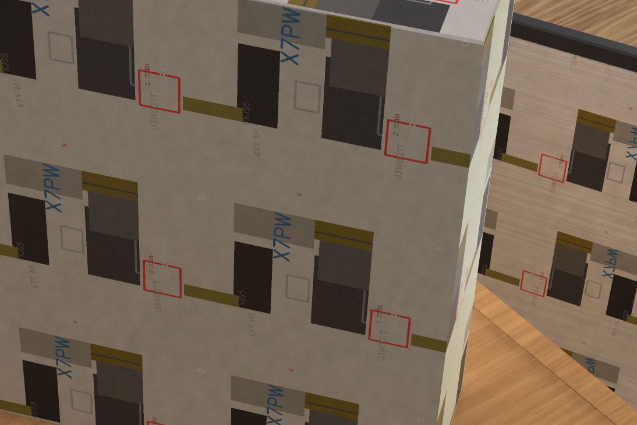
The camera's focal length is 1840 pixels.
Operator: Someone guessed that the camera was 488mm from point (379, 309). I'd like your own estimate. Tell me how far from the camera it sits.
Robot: 596mm
